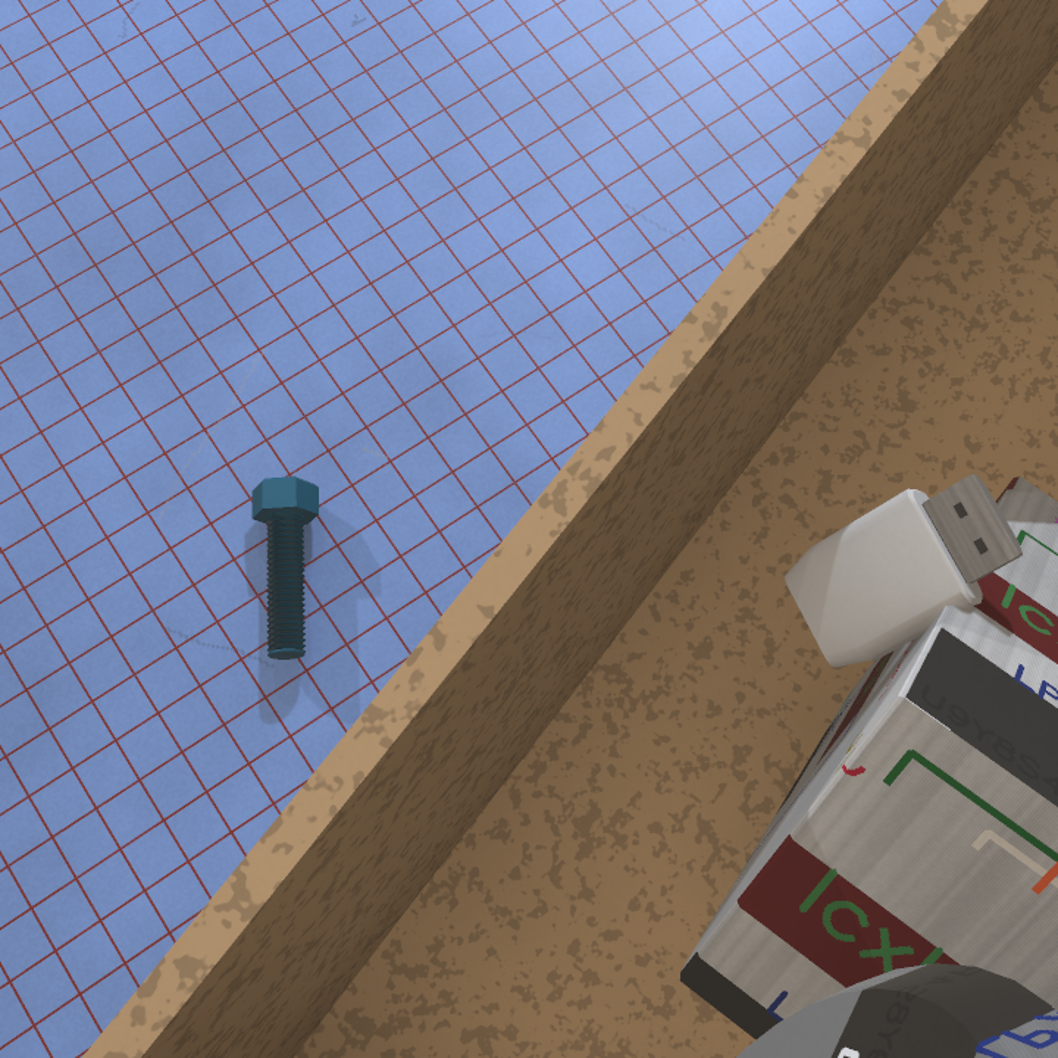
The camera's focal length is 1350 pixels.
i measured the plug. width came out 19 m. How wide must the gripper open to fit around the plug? I think there's been a mix-up: it looks like 19 millimetres, not 19 m.
